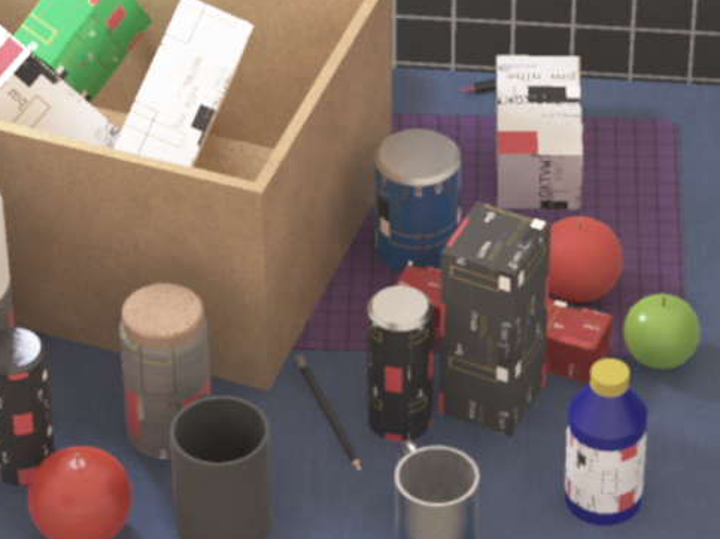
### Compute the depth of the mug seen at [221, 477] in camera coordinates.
9.3 ft

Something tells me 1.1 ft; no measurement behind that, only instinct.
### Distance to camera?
9.3 ft

